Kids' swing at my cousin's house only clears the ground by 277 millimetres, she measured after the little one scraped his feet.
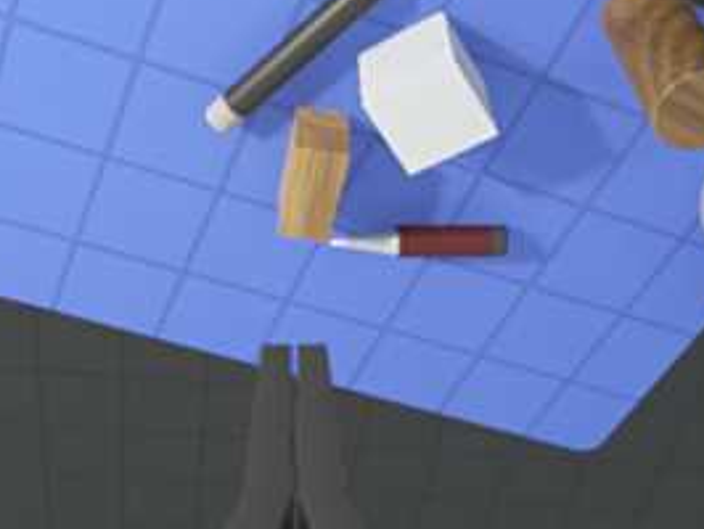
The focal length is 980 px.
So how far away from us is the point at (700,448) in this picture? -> approximately 621 millimetres
